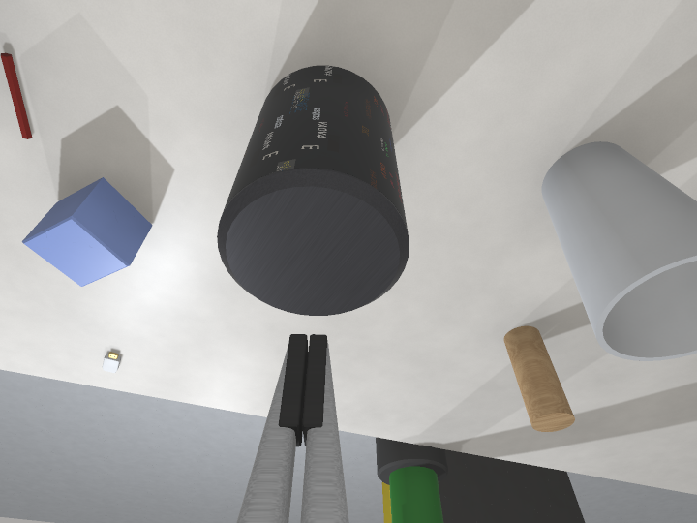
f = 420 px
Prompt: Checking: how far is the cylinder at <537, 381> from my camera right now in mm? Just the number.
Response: 325

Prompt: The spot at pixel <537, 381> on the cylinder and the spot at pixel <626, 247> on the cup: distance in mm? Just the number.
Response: 175

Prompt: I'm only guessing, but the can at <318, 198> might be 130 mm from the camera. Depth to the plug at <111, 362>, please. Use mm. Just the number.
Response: 391

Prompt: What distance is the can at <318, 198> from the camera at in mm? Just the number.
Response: 142

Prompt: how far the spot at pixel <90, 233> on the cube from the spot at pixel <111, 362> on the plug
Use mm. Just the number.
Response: 200

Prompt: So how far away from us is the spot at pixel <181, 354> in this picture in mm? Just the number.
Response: 393

